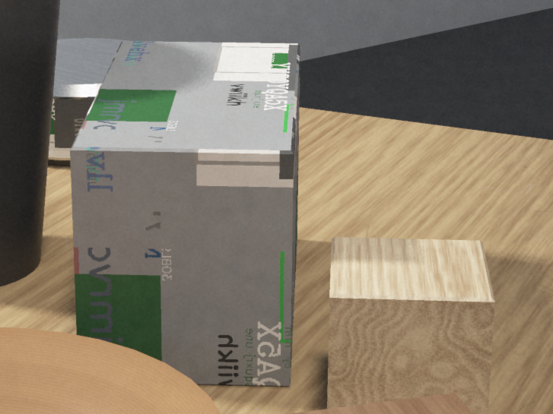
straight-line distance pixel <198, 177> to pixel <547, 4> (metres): 4.69
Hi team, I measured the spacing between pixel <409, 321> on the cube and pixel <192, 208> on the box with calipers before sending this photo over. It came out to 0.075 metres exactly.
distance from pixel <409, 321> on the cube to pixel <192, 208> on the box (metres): 0.075
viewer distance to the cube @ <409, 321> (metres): 0.462
